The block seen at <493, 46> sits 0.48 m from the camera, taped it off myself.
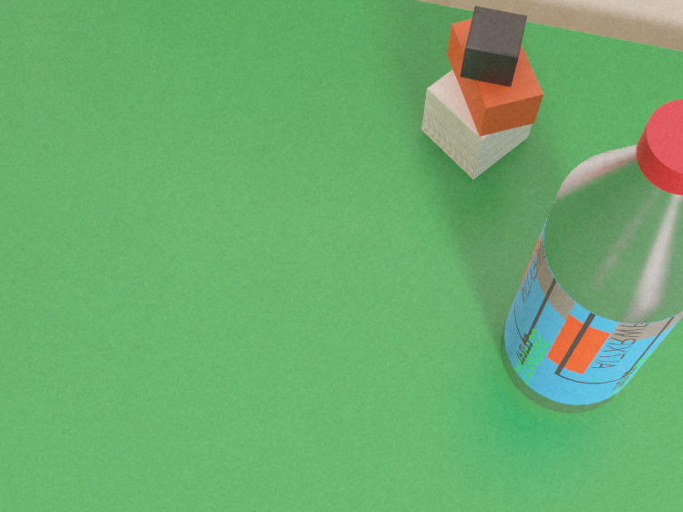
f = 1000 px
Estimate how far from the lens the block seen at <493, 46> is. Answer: 0.48 m
